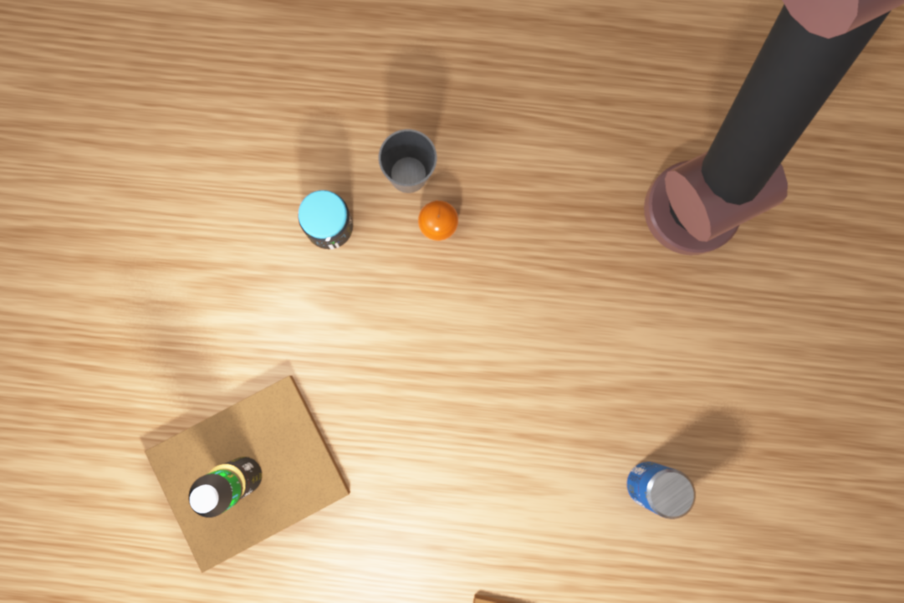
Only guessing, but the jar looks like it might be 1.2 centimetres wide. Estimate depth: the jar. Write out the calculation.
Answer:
Real span ≈ 7.2 cm
Edges: (302, 231), (348, 208)
Apparent span = √((348 − 302)² + (231 − 208)²) = 51 px
Focal length ≈ 870 px
Distance from the camera = focal length × real span ÷ apparent span = 870 × 7.2 ÷ 51 = 122.8 cm
